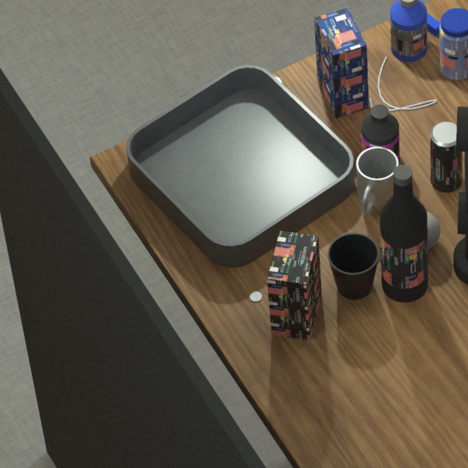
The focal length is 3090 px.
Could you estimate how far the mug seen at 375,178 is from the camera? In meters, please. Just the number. 5.2
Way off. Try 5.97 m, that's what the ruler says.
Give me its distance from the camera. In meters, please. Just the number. 5.97
